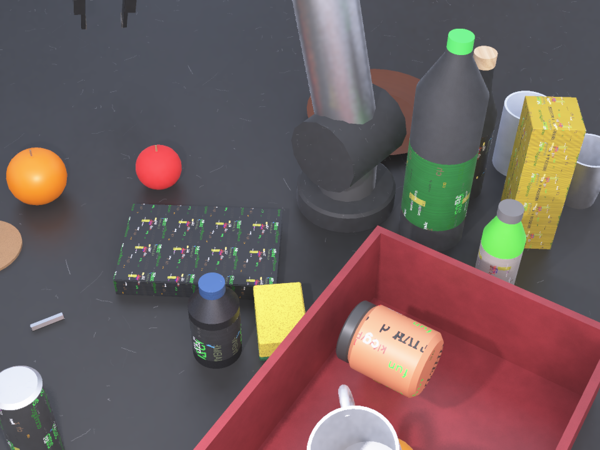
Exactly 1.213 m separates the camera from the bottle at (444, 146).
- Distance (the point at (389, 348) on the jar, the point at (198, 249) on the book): 0.385 m
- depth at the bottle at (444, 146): 1.213 m
